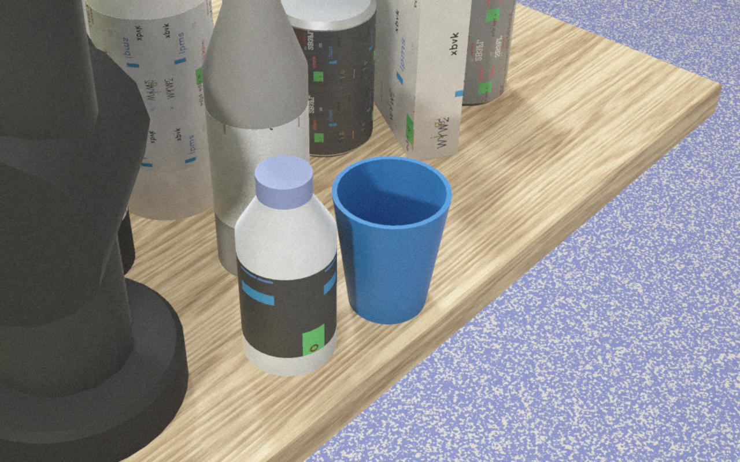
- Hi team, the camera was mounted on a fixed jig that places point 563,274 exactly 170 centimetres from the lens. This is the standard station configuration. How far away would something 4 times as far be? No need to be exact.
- That comes to 680 centimetres.
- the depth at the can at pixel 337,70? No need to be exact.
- 59 centimetres from the camera.
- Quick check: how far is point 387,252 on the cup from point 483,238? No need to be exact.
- 11 centimetres
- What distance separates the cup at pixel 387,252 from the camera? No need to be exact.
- Depth: 48 centimetres.
